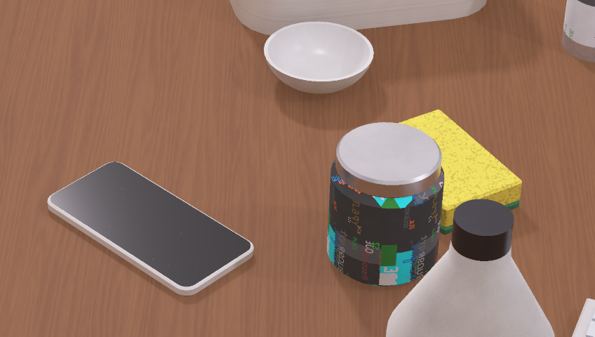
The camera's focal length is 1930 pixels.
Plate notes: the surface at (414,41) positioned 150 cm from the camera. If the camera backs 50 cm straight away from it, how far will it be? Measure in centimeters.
200
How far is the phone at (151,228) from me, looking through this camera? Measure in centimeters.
129.1
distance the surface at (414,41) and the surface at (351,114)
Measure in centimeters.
11.3
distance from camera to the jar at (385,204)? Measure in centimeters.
121.6
